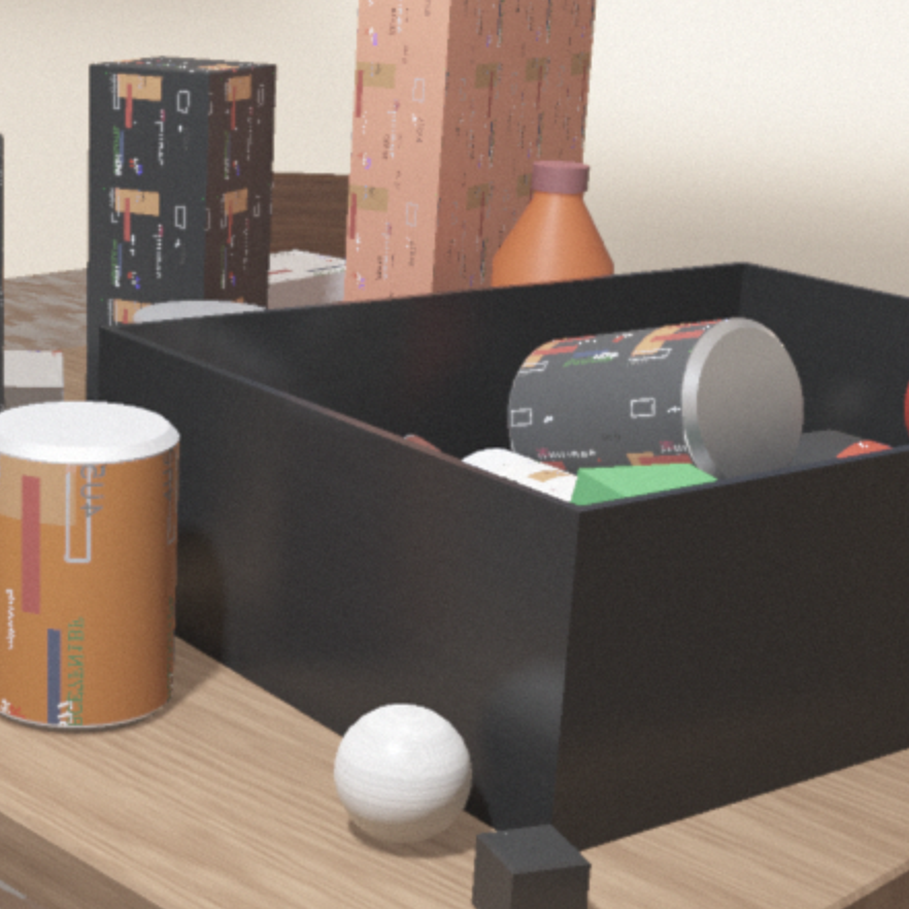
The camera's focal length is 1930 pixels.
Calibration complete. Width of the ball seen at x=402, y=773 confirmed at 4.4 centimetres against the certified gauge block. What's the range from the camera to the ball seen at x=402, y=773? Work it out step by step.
Physical size = 4.4 cm (as stated)
Edges: (334, 773), (470, 773)
Size in the image = 470 - 334 = 136 px
Depth = focal length * physical size / size in the image = 1930 * 4.4 / 136 = 62.4 cm
